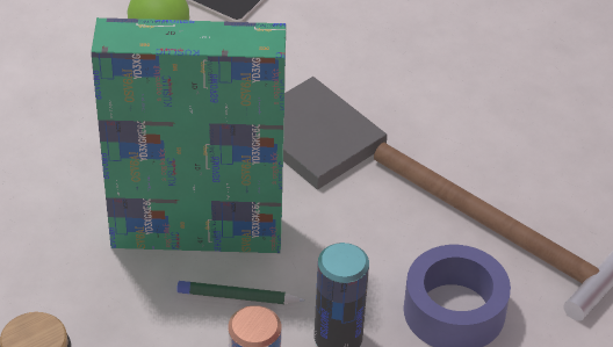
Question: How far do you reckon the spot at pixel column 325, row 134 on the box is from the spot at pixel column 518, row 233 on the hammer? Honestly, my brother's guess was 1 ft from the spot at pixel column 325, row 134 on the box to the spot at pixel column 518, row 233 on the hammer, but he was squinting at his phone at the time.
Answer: 0.9 ft

